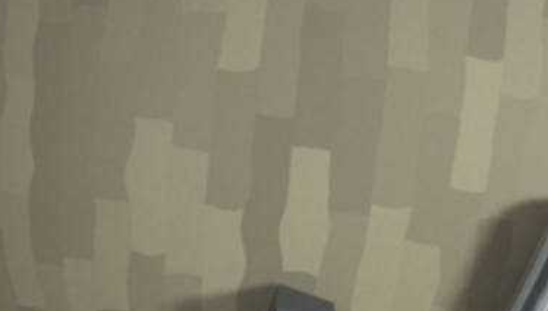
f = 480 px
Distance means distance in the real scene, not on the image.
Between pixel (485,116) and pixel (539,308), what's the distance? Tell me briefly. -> Straight-line distance, pixel (485,116) to pixel (539,308): 71 mm.
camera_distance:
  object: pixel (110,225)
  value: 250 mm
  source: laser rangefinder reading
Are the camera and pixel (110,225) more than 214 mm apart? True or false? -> true
